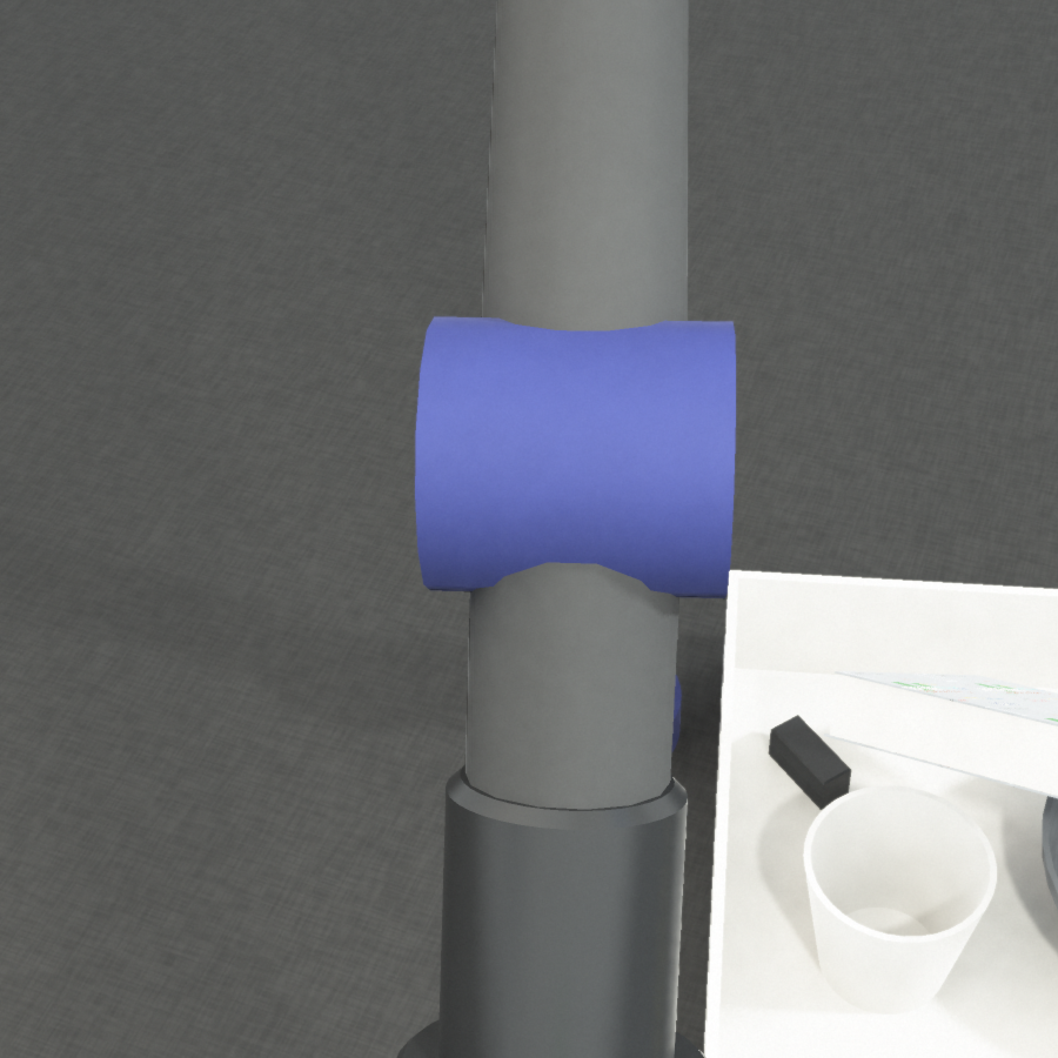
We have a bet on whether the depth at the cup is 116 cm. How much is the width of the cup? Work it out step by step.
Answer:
Distance from the camera ≈ 85.6 cm
Endpoints: (811, 911), (995, 883)
Apparent size = √((995 − 811)² + (911 − 883)²) = 186 px
Focal length ≈ 1900 px
True size = distance from the camera × apparent size ÷ focal length = 85.6 × 186 ÷ 1900 = 8.4 cm
